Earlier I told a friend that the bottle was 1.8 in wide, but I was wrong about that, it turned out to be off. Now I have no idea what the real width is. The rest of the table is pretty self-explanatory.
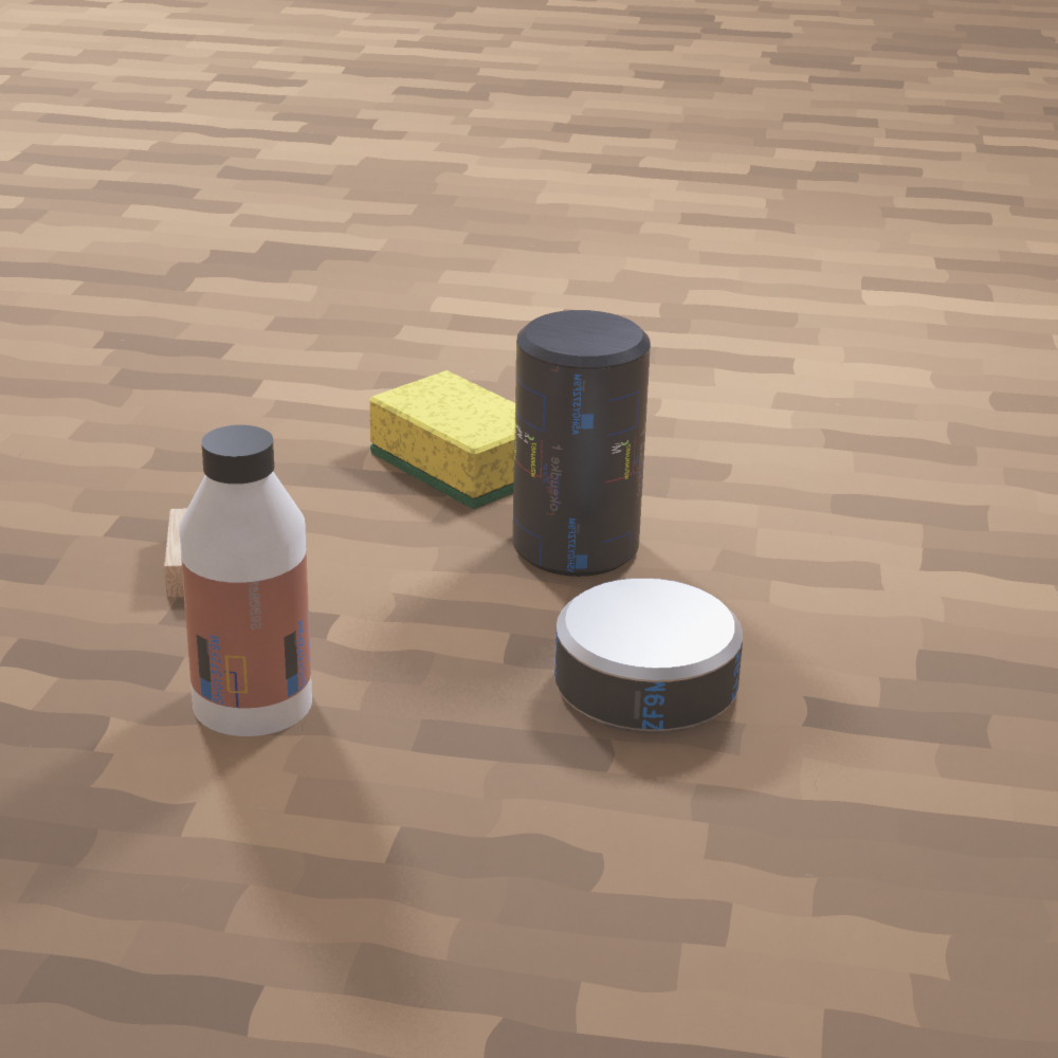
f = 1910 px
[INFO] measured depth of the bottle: 31.8 in
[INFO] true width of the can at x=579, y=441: 2.6 in
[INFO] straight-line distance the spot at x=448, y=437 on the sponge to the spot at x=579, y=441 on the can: 4.7 in
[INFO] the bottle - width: 2.1 in
